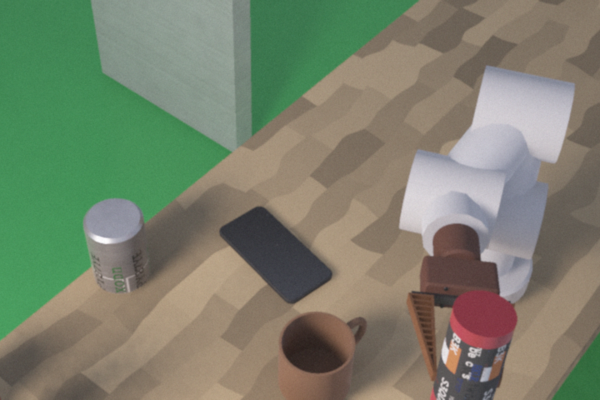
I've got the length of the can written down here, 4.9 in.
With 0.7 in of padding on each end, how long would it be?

6.3 in

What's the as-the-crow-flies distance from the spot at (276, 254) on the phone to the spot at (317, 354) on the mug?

6.4 in

